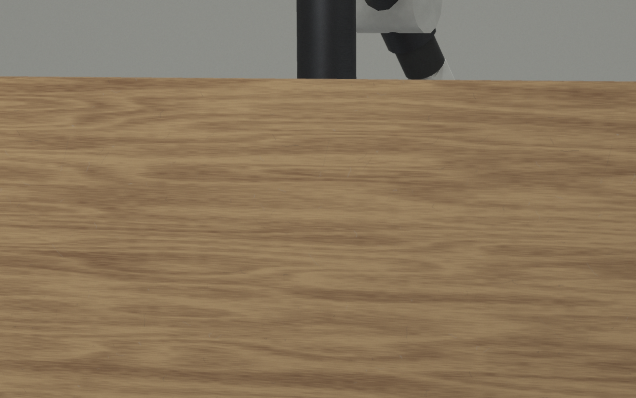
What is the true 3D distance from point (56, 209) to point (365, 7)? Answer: 1097 mm
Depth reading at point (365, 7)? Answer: 1989 mm
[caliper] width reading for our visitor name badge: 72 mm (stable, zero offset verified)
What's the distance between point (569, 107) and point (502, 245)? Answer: 98 mm
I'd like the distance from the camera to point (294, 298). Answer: 930 mm
